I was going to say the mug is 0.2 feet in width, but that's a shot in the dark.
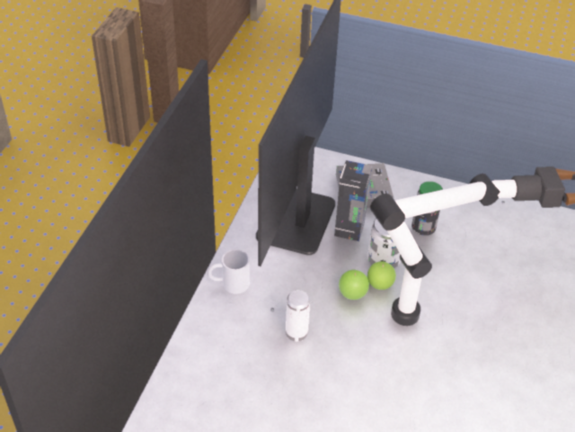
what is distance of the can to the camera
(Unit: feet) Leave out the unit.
6.7

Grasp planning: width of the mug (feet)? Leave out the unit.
0.3

